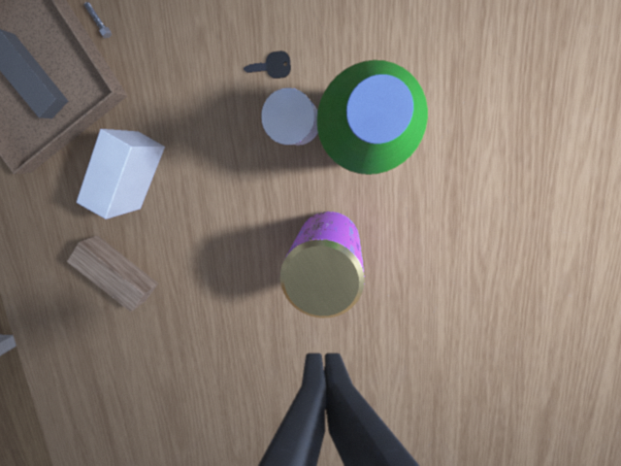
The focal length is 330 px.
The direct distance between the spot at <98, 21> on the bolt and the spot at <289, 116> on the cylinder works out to 24 centimetres.
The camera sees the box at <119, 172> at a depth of 31.5 centimetres.
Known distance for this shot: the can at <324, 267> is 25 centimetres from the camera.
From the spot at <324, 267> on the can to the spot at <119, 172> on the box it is 22 centimetres.
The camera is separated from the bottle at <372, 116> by 15.5 centimetres.
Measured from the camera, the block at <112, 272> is 37.3 centimetres away.
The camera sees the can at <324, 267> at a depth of 25 centimetres.
